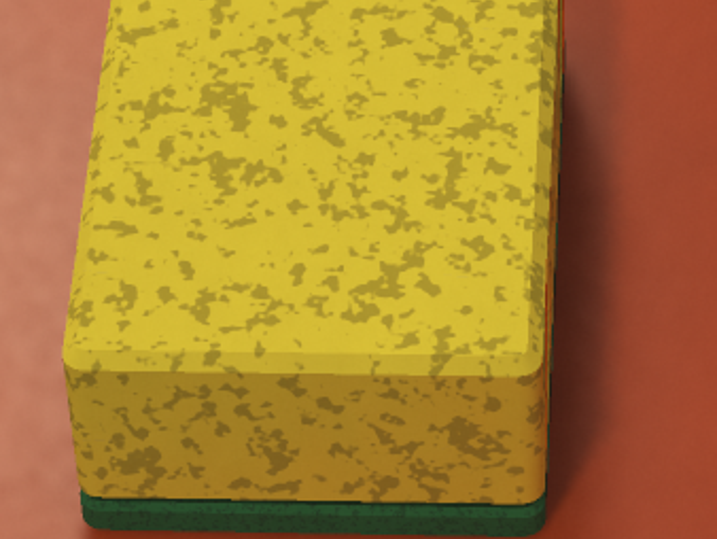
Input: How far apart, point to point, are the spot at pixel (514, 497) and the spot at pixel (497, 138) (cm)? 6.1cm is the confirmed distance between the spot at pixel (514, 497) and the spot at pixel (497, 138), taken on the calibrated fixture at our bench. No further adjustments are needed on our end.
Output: 6.1
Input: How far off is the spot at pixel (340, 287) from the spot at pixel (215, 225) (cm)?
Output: 2.6
